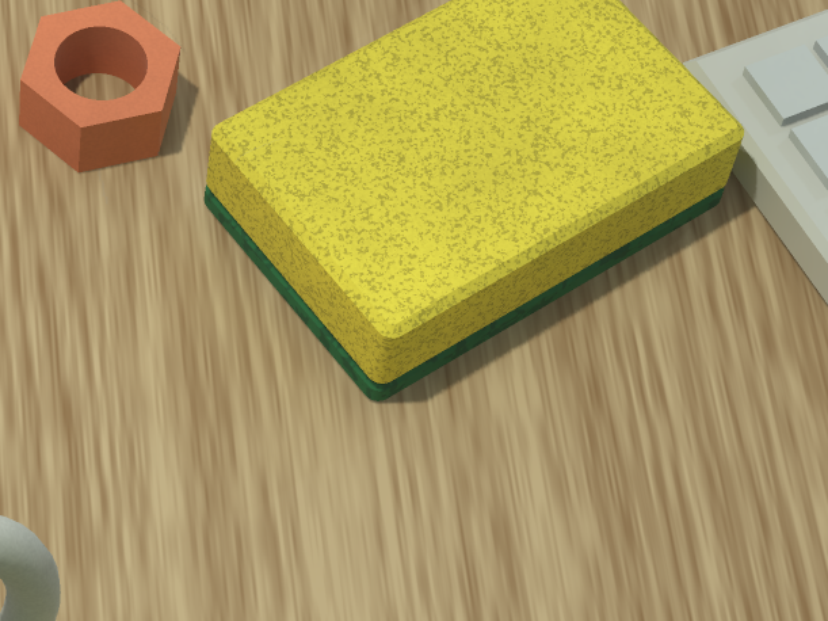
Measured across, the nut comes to 3.4 cm.
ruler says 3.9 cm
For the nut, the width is 3.9 cm.
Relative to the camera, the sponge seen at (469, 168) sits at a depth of 72.9 cm.
